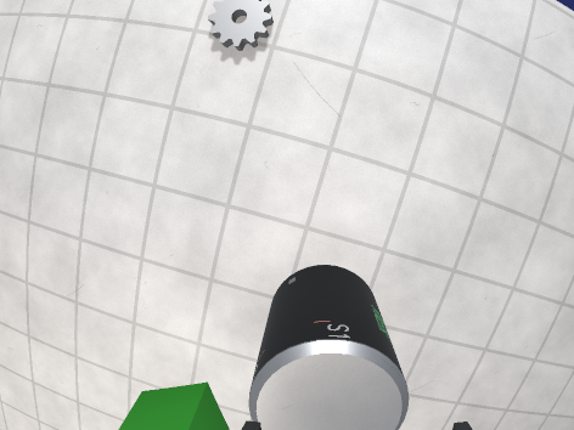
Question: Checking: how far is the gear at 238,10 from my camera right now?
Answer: 8.7 inches

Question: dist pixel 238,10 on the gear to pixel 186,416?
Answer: 10.6 inches

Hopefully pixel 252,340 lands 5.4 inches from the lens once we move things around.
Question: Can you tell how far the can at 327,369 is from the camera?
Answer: 6 inches

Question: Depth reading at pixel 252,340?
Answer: 10.7 inches

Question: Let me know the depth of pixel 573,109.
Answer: 8.8 inches

